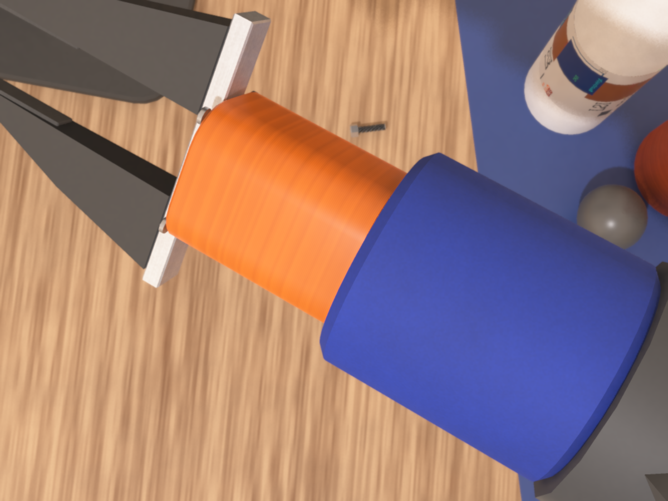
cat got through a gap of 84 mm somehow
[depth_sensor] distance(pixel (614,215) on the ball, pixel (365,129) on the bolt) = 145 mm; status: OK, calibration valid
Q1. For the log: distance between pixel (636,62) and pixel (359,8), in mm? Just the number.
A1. 183

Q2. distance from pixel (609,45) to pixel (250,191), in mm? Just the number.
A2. 241

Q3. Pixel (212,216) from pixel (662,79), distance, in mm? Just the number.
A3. 382

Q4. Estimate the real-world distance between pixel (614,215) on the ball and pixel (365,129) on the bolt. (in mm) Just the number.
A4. 145

